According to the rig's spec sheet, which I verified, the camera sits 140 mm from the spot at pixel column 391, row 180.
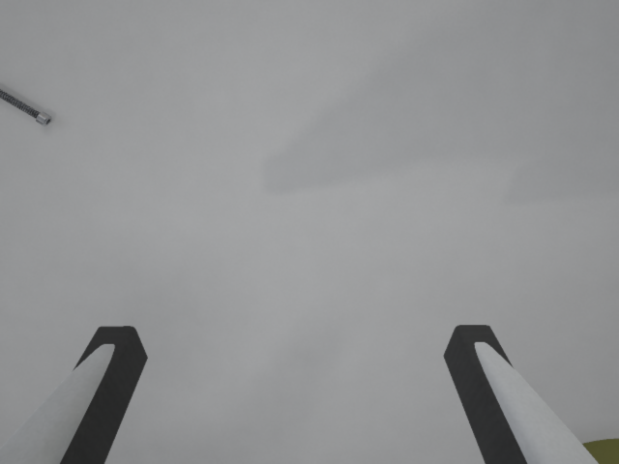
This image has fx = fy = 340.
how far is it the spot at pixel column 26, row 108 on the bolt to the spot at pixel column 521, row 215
Straight line: 199 mm.
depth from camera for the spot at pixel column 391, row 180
The stated value is 140 mm.
